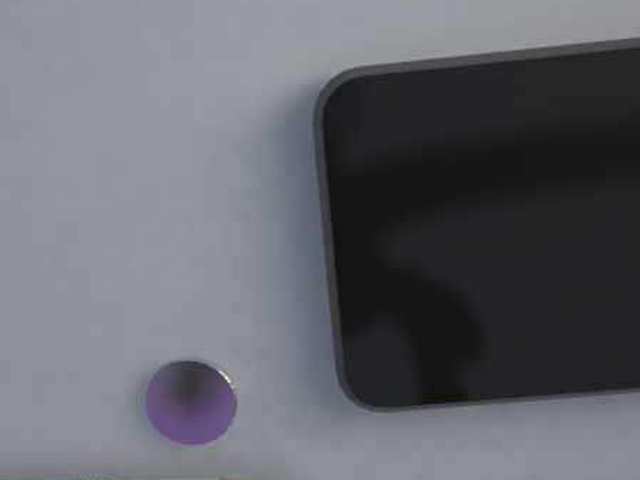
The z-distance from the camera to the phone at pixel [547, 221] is 5.3 inches.
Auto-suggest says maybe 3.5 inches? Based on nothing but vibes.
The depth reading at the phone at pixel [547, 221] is 5.3 inches.
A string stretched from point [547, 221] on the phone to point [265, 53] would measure 2.7 inches.
